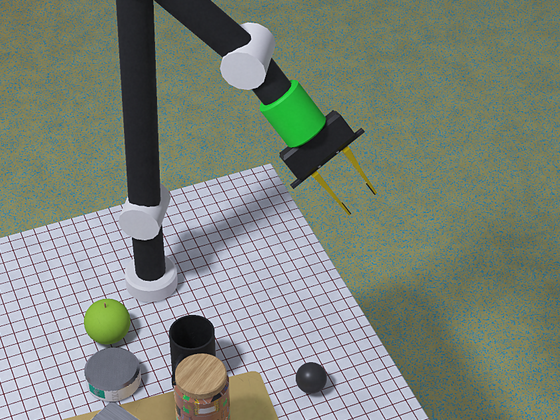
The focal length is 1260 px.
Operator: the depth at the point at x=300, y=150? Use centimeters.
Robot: 181
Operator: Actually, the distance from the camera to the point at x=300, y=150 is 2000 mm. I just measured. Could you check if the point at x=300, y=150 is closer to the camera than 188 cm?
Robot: No
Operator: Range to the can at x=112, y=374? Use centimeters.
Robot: 211
